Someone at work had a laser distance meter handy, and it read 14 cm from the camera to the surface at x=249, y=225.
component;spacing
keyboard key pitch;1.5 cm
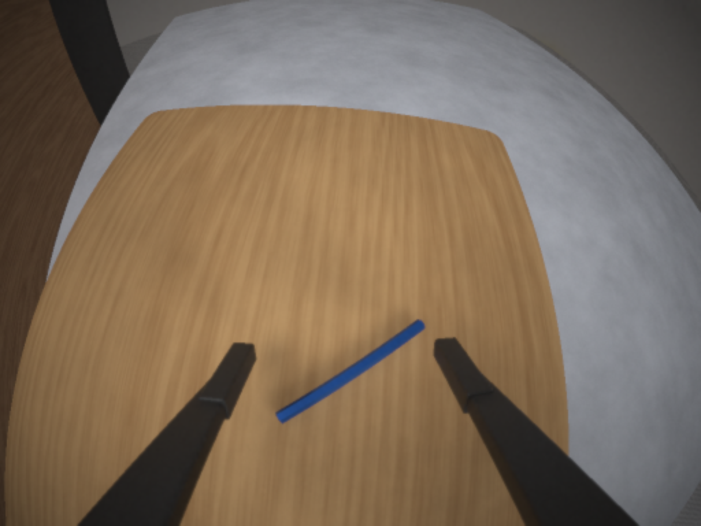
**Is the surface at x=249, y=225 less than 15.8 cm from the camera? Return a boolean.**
True

